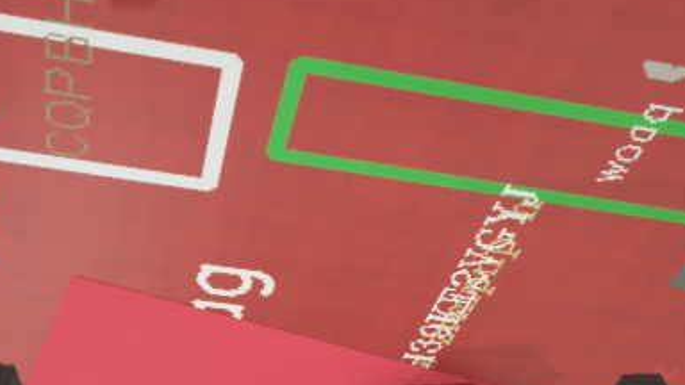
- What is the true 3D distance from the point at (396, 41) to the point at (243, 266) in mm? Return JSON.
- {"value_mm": 63}
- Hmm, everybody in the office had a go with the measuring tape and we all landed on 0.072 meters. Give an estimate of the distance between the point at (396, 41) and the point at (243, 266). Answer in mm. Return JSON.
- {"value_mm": 72}
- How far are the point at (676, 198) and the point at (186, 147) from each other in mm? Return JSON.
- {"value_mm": 107}
